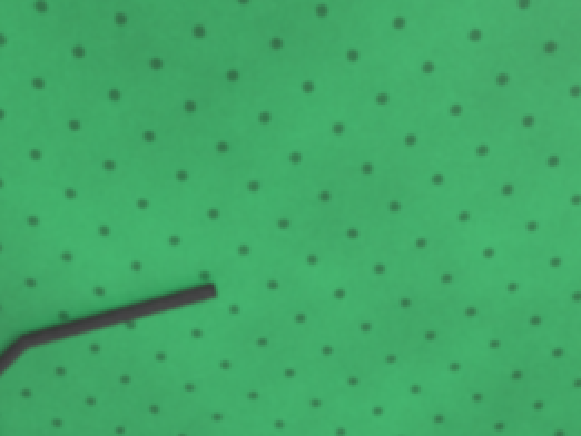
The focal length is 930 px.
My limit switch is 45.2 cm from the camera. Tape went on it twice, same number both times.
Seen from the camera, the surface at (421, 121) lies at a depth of 16.3 cm.
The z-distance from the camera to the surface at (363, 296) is 17.7 cm.
